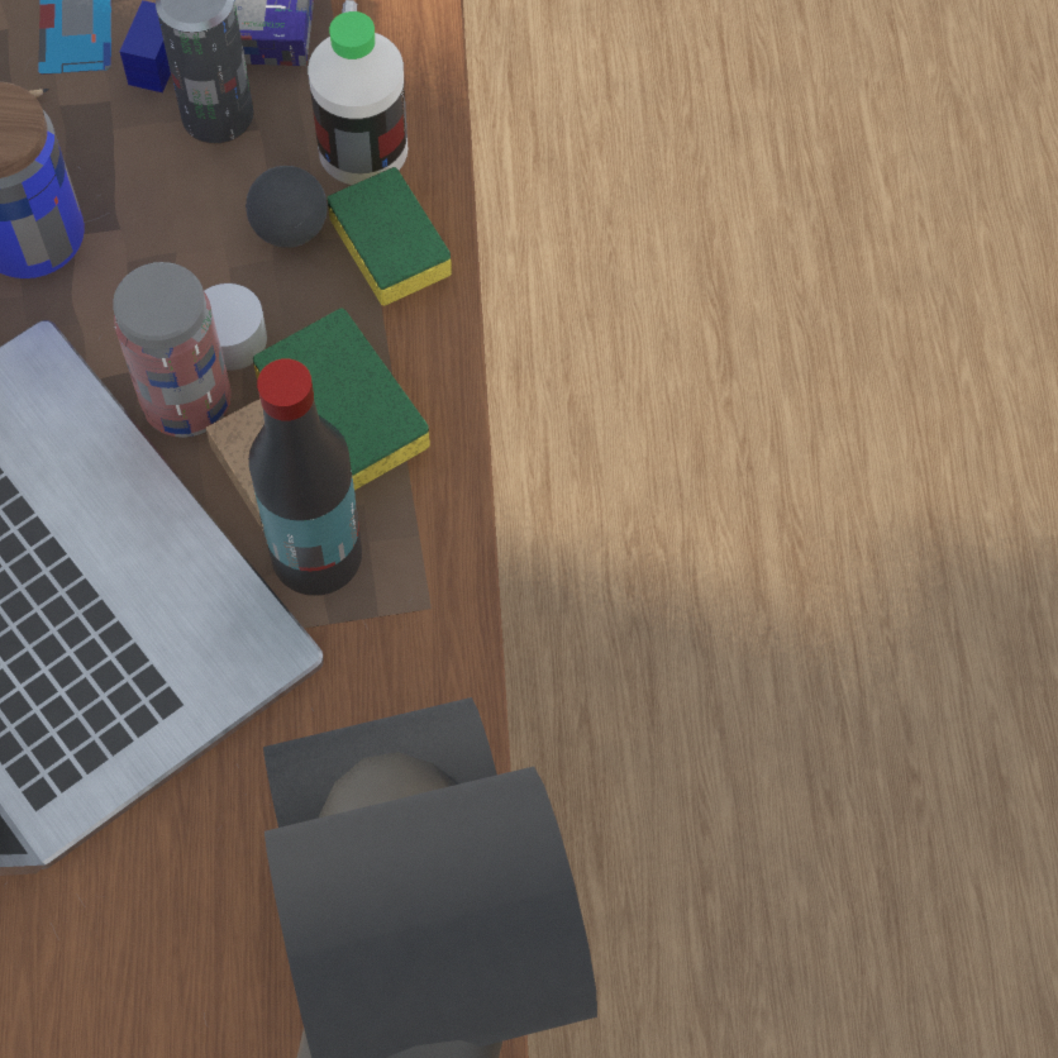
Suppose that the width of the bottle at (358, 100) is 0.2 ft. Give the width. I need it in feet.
0.2 ft.

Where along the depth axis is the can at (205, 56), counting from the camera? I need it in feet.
About 4.4 ft.

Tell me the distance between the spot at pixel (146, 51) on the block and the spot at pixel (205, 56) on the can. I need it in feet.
About 0.3 ft.

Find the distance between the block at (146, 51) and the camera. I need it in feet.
About 4.6 ft.

